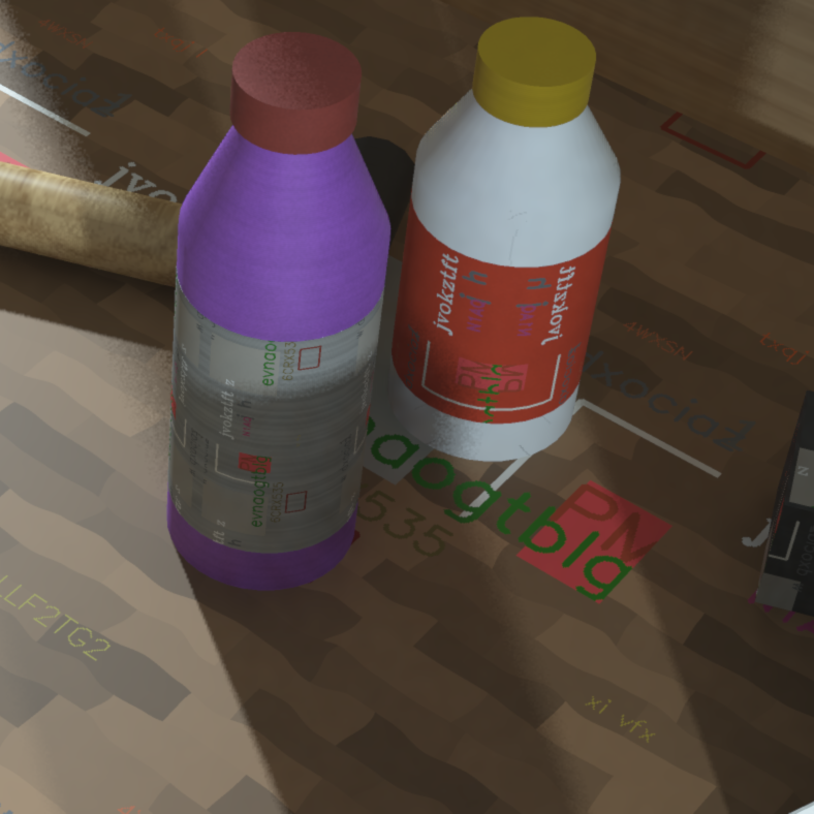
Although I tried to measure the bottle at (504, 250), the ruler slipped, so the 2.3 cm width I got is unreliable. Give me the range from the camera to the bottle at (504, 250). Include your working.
Physical size ≈ 5.3 cm
Opposite edges: (408, 219), (604, 257)
Size in the image = √((604 - 408)² + (257 - 219)²) = 200 px
Focal length ≈ 2420 px
Distance = focal length × physical size / size in the image = 2420 × 5.3 / 200 = 64.1 cm
